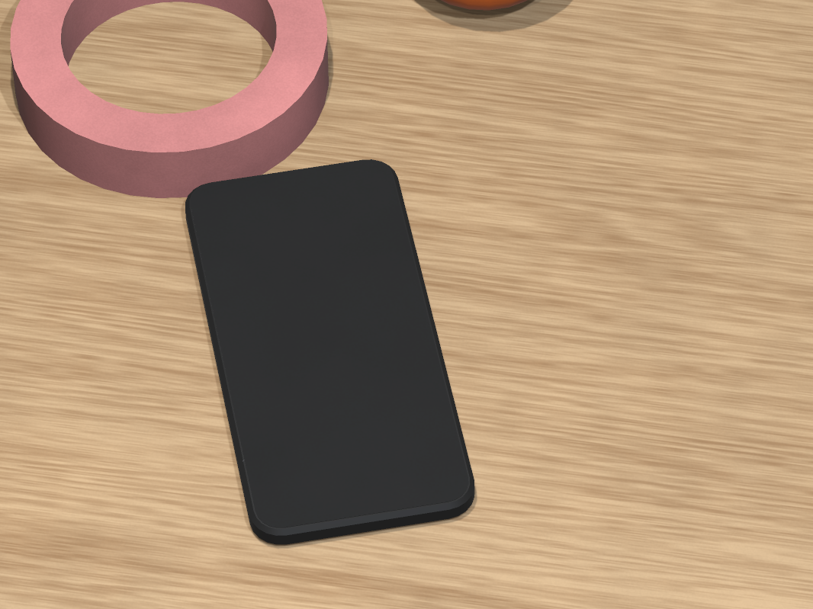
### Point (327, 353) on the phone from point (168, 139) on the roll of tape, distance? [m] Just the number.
0.1

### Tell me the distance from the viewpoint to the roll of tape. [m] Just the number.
1.48

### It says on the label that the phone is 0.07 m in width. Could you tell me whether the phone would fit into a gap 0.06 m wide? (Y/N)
N

